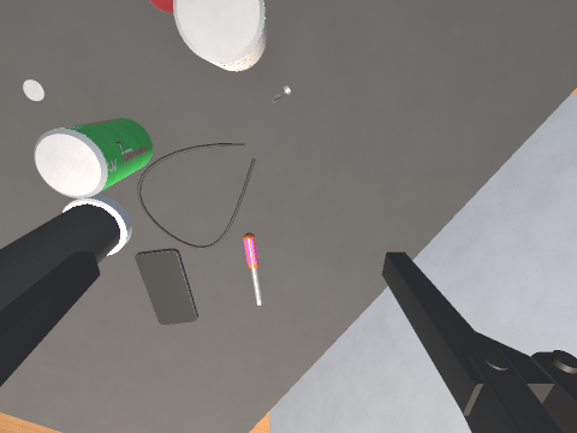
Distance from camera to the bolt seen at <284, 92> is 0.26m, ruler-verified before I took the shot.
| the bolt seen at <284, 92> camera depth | 0.26m |
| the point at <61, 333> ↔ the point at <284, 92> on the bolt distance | 0.41m |
